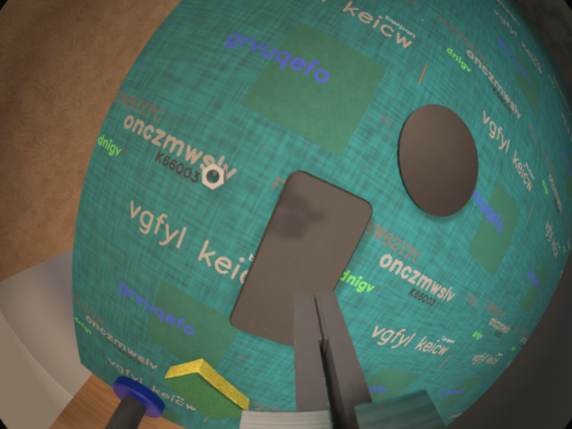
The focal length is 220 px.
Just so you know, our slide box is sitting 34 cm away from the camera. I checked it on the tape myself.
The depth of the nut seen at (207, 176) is 15 cm.
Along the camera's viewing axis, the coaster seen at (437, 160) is 15 cm out.
